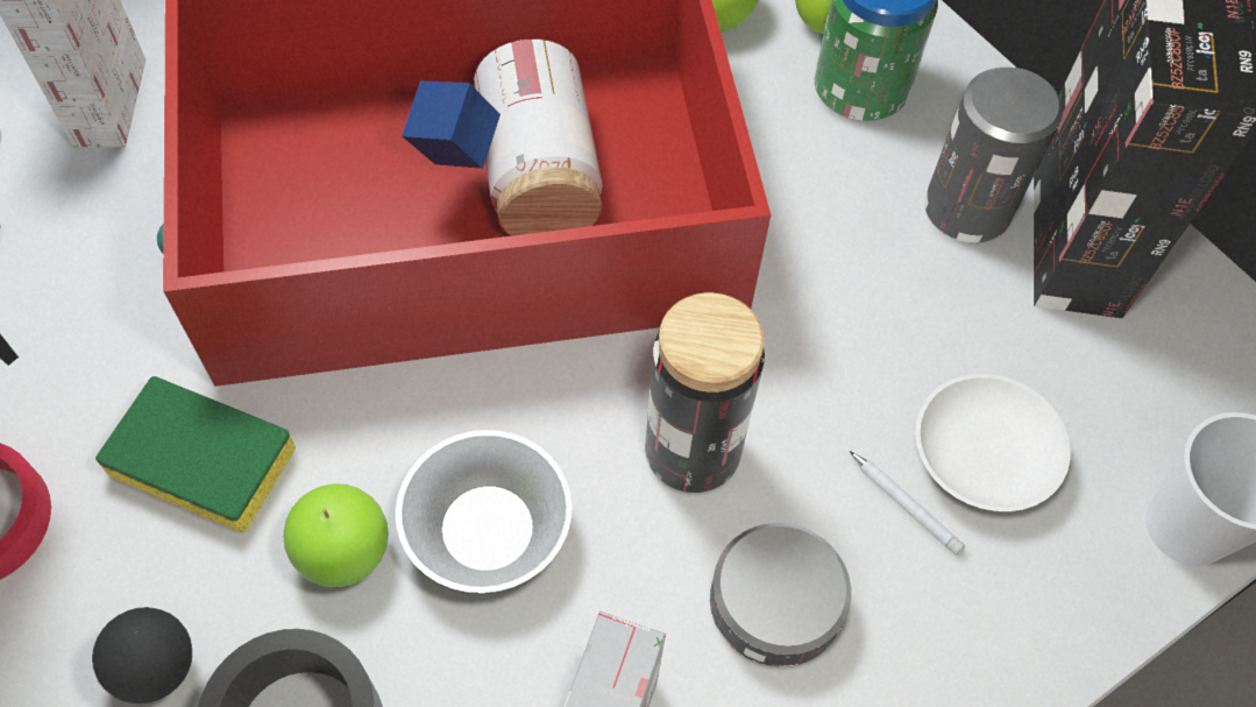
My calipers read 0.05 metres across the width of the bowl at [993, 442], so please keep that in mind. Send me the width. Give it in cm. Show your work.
Actual span ≈ 5.0 cm (as stated)
Answer: 5.0 cm
